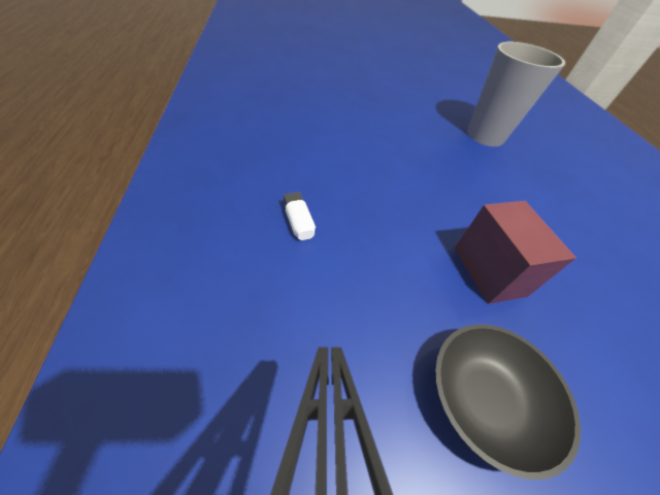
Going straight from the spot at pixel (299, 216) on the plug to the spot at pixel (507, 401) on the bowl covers 0.198 metres.
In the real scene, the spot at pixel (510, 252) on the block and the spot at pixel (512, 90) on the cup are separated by 0.228 metres, point to point.
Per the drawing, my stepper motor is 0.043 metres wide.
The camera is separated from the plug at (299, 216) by 0.255 metres.
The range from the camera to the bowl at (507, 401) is 0.188 metres.
